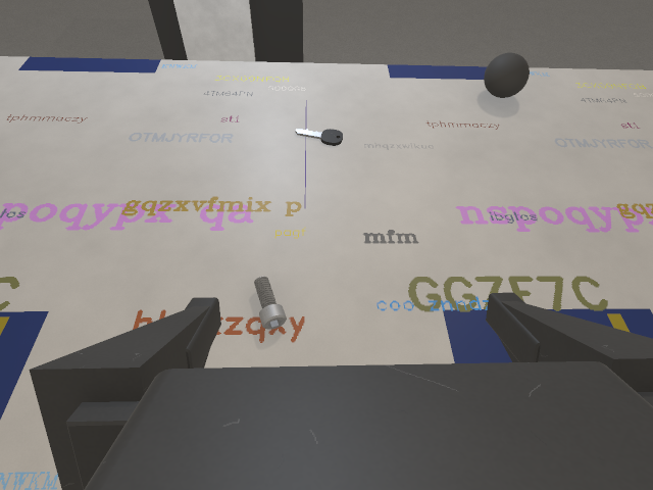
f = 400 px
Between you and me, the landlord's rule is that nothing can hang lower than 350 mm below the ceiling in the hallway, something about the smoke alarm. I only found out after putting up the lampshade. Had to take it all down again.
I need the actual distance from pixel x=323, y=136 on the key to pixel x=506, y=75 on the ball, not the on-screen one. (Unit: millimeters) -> 193
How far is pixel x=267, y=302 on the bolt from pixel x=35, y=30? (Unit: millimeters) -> 2468
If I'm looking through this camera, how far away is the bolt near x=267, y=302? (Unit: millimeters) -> 254
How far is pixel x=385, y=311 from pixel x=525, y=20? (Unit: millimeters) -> 2587
